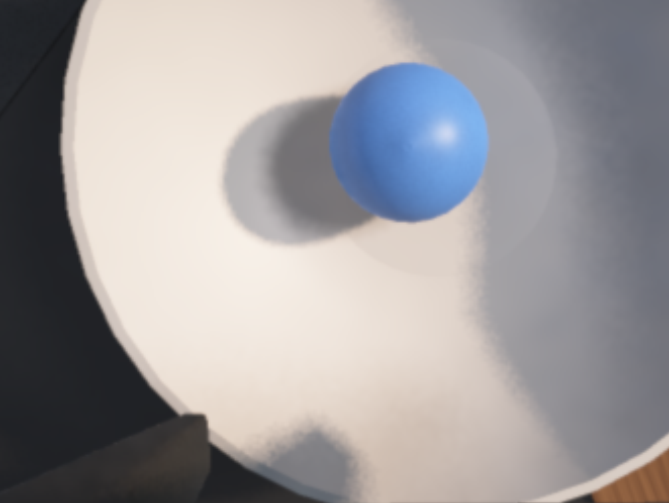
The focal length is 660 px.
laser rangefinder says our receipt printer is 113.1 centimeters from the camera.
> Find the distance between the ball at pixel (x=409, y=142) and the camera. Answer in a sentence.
That's 16.2 centimeters.
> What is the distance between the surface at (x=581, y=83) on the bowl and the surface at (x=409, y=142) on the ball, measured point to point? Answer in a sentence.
It comes to 6.9 centimeters.
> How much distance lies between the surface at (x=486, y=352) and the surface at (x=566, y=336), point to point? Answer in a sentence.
I get 2.6 centimeters.
